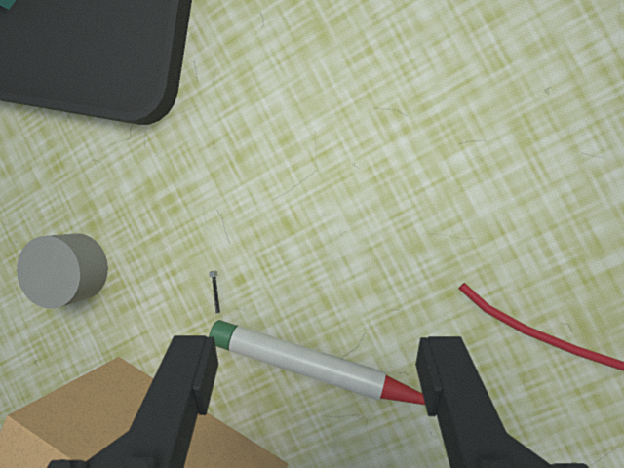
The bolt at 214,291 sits 10.2 inches from the camera.
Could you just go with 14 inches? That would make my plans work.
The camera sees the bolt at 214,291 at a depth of 10.2 inches.
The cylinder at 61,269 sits 10 inches from the camera.
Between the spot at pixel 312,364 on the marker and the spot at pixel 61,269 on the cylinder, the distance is 6.1 inches.
